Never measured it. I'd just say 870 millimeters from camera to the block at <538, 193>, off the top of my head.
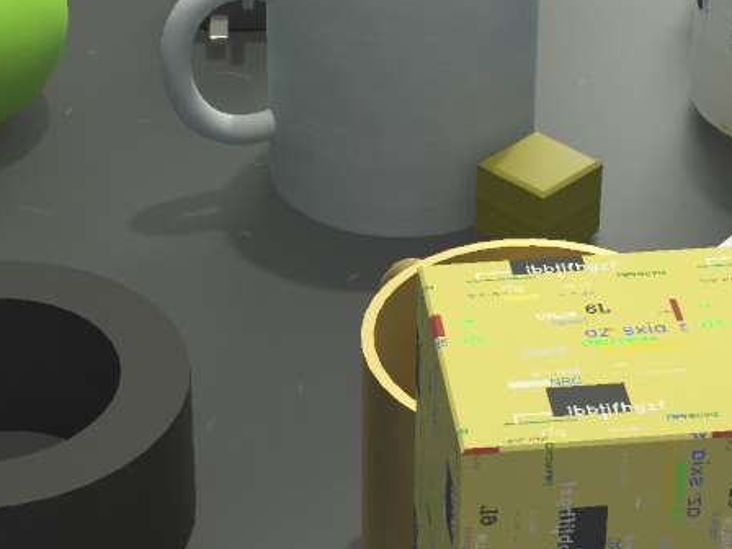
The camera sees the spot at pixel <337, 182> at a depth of 871 millimeters.
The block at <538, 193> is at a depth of 848 millimeters.
